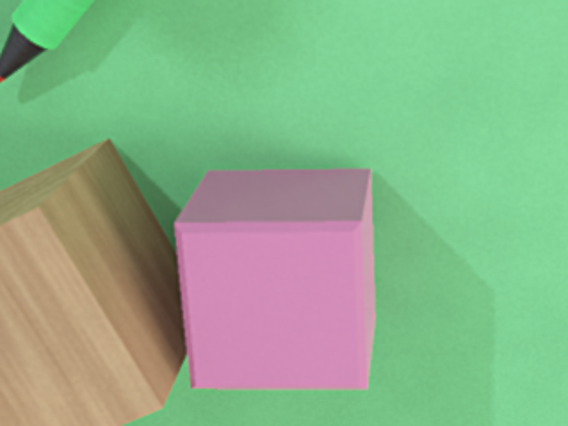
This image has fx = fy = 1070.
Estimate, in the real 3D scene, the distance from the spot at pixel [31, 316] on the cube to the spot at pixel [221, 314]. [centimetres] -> 3.1 cm.
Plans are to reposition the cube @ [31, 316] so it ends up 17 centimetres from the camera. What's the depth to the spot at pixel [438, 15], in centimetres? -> 19.4 cm.
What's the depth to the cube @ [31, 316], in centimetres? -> 18 cm.
